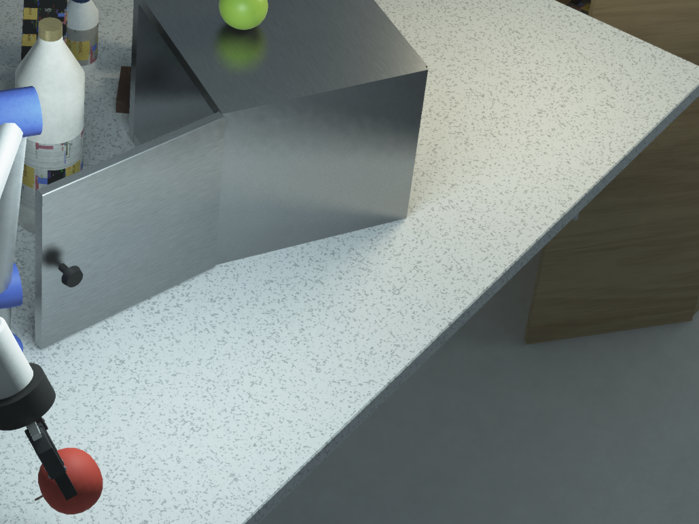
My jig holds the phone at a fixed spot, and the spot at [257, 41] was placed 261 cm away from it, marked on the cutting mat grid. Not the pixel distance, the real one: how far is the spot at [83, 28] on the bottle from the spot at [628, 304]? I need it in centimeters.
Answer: 121
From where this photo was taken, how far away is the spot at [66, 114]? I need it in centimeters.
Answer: 255
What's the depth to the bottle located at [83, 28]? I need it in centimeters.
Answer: 286
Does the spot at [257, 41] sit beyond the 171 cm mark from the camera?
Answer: Yes.
